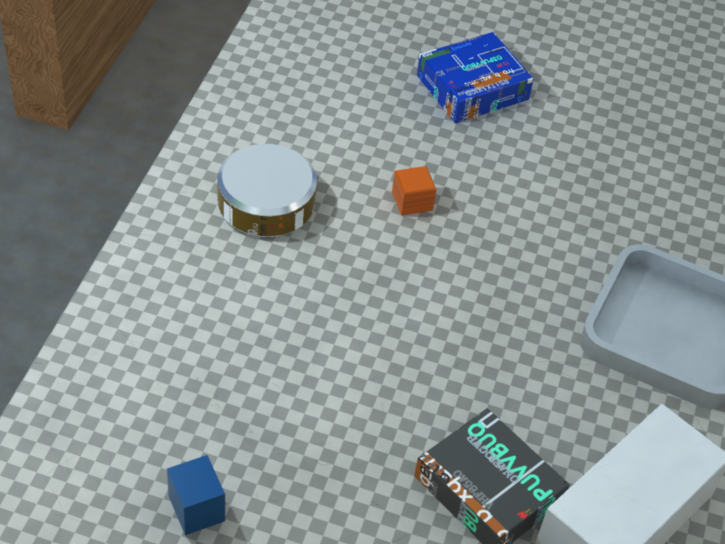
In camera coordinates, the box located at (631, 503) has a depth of 96.5 cm.
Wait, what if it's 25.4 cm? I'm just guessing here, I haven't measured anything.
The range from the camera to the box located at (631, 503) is 96.5 cm.
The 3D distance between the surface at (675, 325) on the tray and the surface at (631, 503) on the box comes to 22.1 cm.
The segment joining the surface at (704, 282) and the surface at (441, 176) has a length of 24.7 cm.
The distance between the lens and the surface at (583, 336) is 111.5 cm.
